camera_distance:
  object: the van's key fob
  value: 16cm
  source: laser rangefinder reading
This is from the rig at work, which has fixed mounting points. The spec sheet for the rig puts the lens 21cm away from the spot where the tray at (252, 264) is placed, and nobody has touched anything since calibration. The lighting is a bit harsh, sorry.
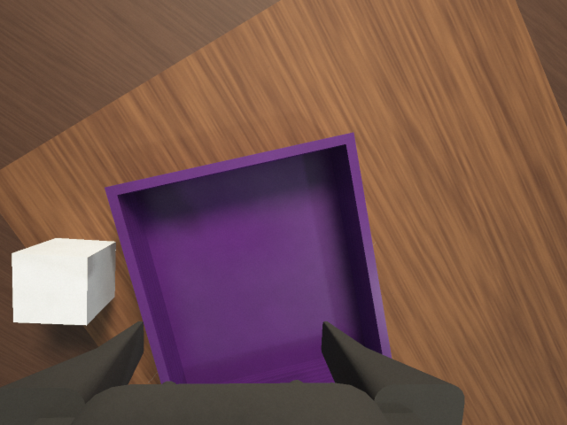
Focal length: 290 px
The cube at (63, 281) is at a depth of 15cm.
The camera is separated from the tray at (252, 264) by 21cm.
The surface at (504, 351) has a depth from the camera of 26cm.
